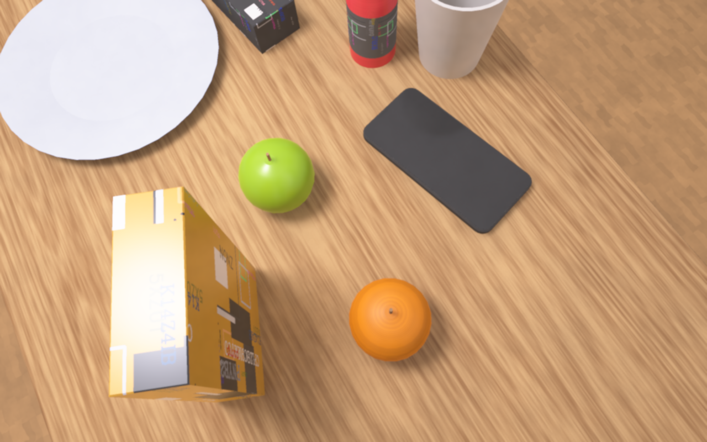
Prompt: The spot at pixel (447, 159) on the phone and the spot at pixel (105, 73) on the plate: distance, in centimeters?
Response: approximately 34.7 cm

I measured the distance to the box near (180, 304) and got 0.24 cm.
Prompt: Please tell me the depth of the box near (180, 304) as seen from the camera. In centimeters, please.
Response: Roughly 25.8 cm. The 0.24 cm figure must have the wrong number or unit.

